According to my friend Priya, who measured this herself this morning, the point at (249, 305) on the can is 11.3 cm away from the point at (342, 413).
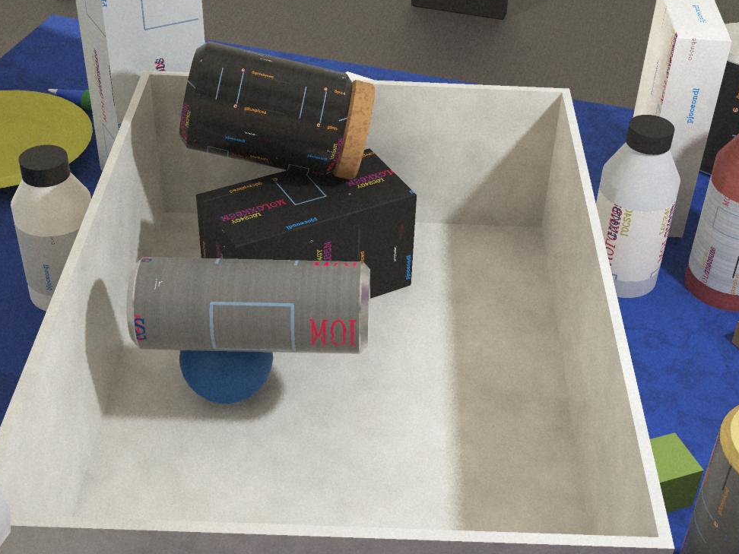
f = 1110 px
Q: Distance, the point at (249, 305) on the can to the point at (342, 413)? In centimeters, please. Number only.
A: 11.3
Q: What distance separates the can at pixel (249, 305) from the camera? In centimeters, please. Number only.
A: 61.2
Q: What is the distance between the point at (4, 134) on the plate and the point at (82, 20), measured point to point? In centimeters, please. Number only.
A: 16.9
